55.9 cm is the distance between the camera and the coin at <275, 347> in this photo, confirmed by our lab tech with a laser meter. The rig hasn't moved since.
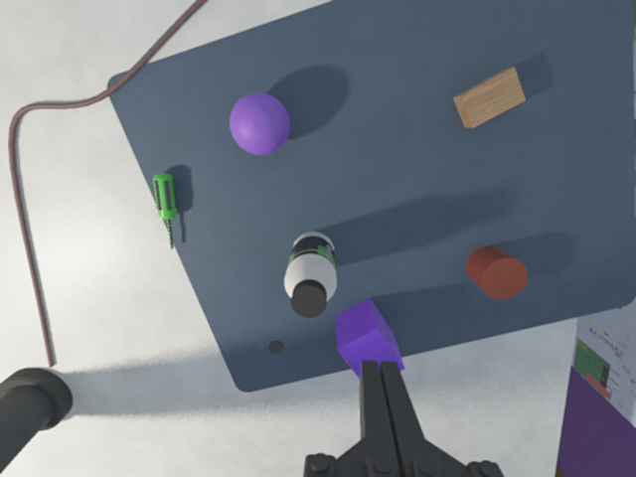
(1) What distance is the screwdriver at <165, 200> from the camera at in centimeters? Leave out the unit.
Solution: 46.5
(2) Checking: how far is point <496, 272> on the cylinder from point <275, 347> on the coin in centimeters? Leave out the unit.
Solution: 34.7
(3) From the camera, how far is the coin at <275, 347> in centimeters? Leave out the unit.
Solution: 55.9
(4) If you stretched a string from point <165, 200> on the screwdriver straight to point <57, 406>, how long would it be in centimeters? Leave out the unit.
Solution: 41.8
